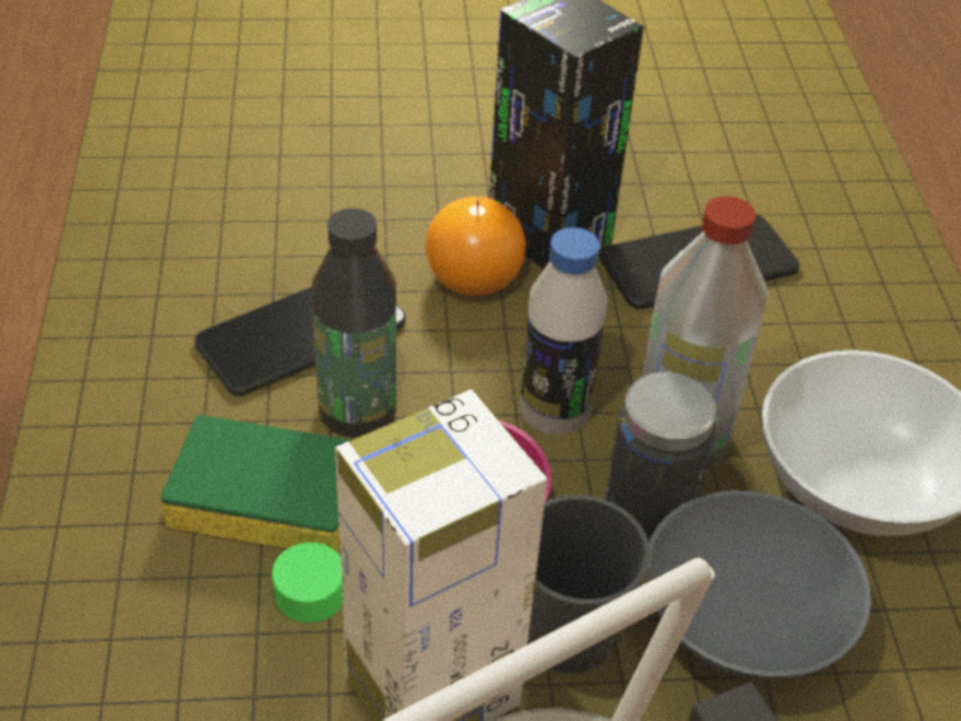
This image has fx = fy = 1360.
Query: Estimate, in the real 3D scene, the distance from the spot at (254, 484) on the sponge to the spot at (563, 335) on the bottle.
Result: 21.8 centimeters
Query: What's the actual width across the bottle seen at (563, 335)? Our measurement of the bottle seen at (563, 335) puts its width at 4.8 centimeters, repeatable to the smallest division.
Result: 4.8 centimeters
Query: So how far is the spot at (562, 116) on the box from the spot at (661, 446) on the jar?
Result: 27 centimeters
